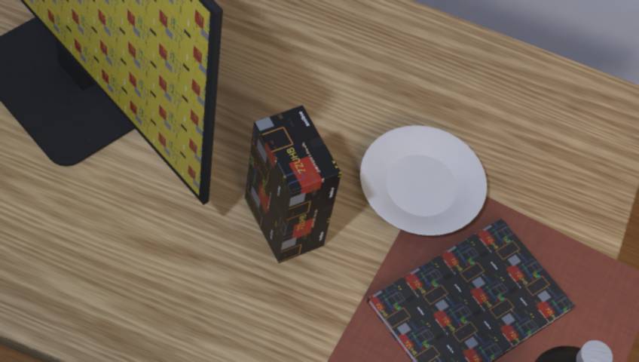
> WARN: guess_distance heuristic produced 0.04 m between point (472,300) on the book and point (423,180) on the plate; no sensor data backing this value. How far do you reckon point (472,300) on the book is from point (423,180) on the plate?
About 0.18 m
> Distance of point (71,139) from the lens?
About 1.56 m
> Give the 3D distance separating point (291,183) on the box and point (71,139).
About 0.34 m
